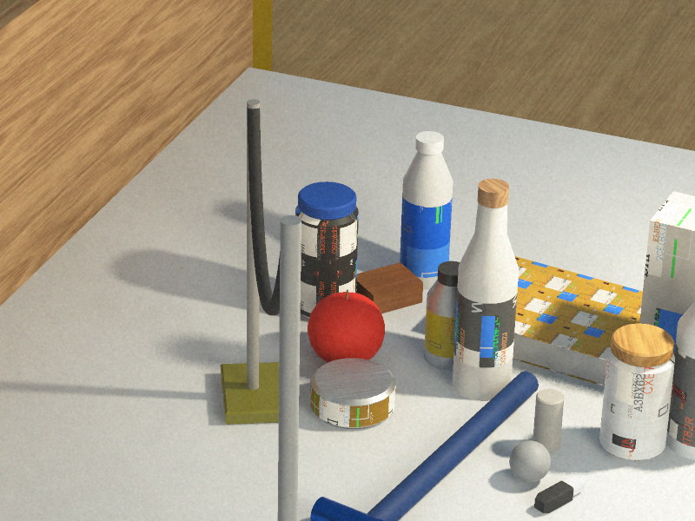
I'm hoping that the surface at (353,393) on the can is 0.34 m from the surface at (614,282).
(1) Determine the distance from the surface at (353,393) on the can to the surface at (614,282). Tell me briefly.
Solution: Looks like 0.41 m.
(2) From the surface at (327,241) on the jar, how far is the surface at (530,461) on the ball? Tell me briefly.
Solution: Around 0.36 m, point to point.
